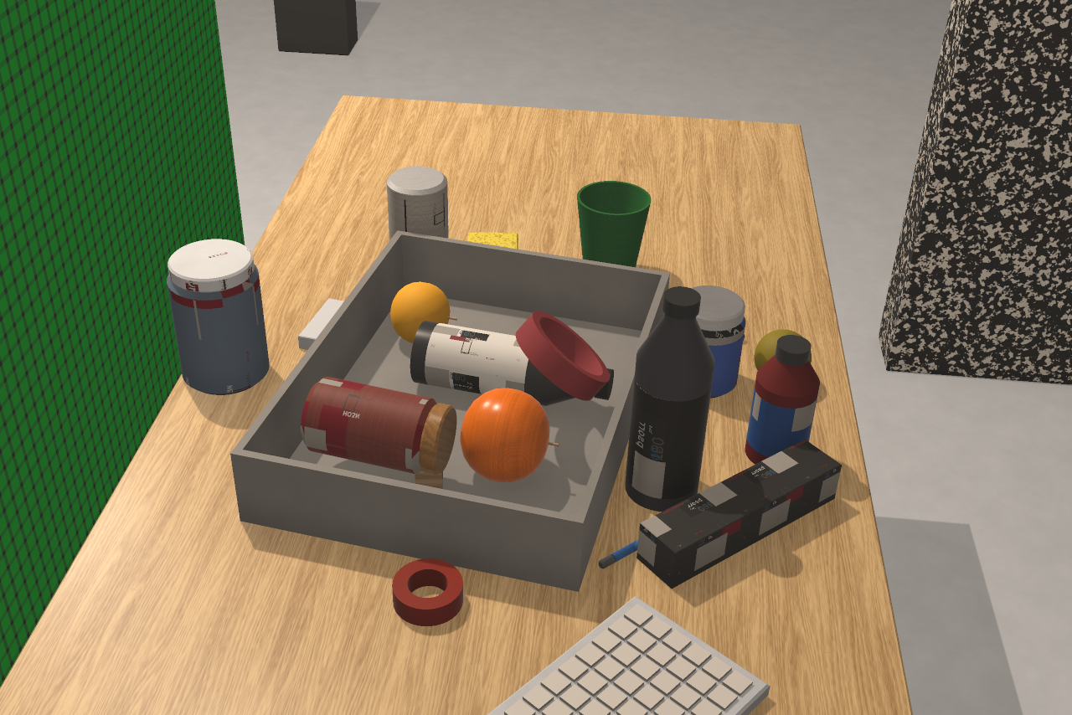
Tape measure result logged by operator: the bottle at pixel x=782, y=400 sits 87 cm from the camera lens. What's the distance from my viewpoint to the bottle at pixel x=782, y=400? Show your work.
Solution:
Distance from the camera = 87.0 cm (your figure)
Answer: 87.0 cm
